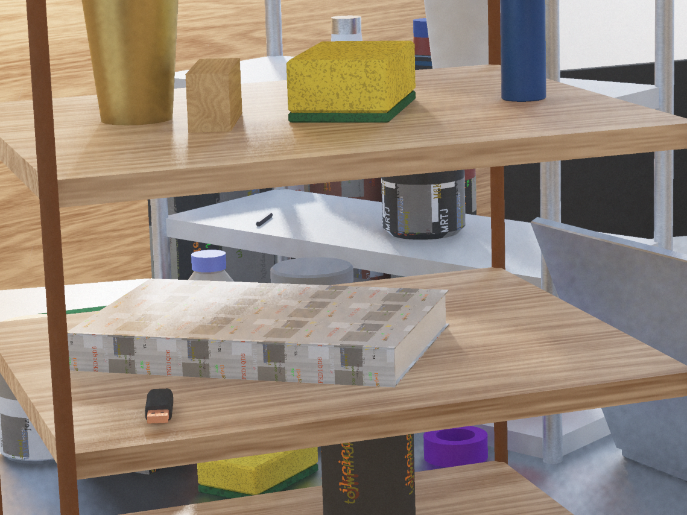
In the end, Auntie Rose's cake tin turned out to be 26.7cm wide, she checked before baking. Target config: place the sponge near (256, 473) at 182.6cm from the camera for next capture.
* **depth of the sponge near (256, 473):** 150.5cm
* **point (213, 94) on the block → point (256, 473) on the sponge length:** 40.2cm
